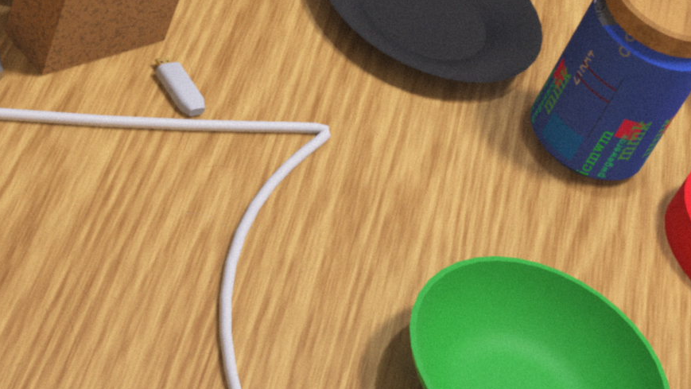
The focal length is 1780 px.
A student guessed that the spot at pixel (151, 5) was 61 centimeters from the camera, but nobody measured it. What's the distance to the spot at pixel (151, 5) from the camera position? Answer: 92 centimeters.
